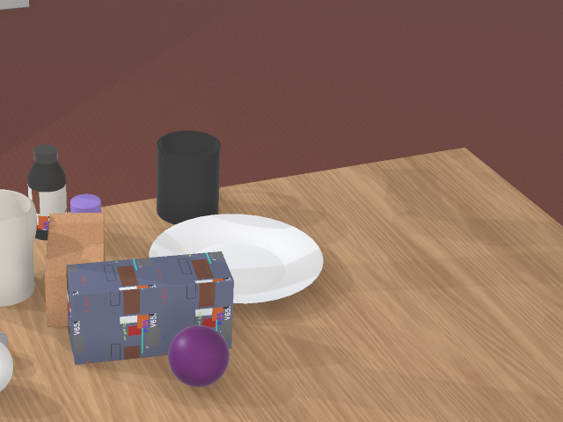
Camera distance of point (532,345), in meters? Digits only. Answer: 1.56
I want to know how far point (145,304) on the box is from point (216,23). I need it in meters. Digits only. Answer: 3.06
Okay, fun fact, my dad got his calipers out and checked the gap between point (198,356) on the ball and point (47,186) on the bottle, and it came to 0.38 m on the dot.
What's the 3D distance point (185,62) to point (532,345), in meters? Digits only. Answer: 2.71
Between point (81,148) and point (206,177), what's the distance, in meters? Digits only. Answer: 1.9
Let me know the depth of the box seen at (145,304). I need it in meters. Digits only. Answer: 1.47
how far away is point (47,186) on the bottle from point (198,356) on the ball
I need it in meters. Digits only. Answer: 0.38
